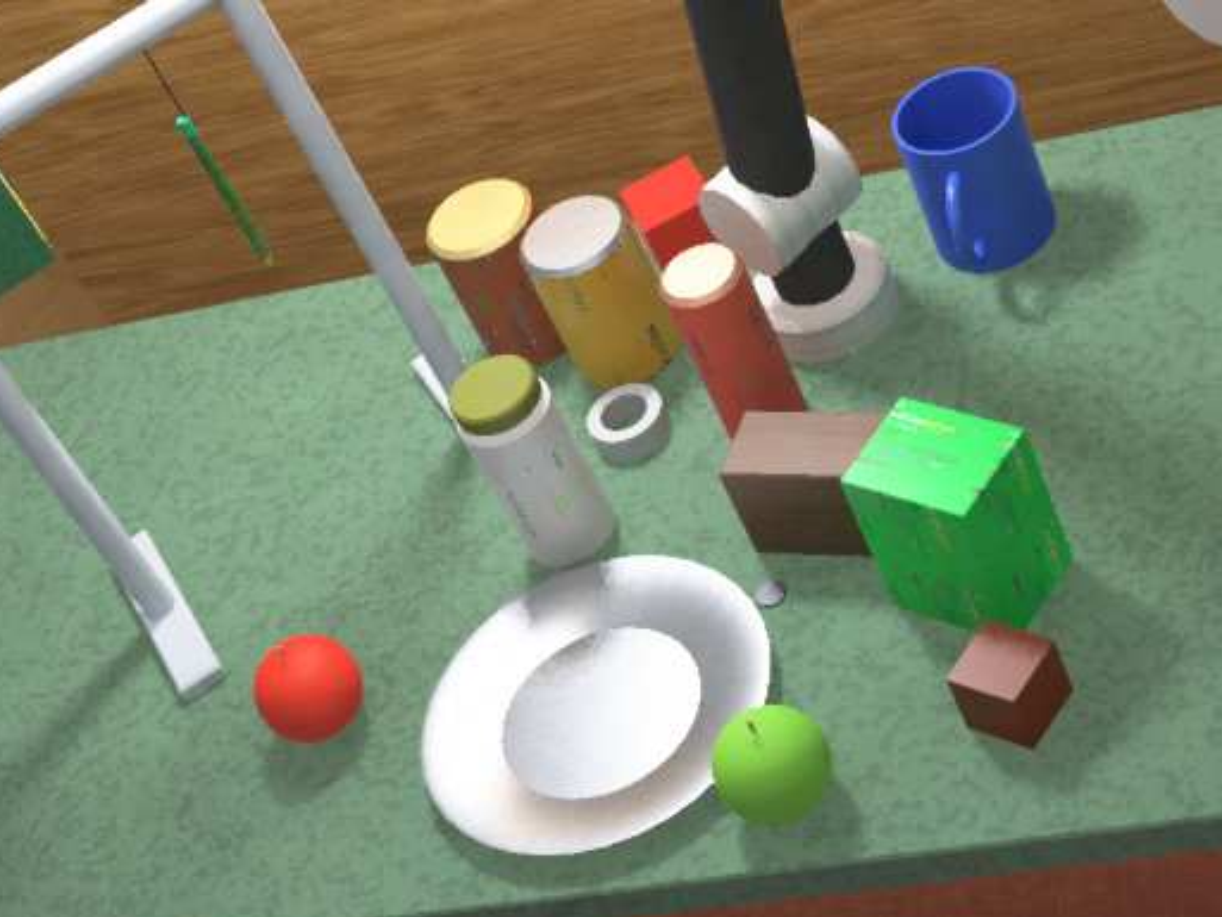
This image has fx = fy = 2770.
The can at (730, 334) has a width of 0.05 metres.
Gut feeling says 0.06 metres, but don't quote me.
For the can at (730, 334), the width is 0.05 metres.
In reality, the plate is 0.22 metres wide.
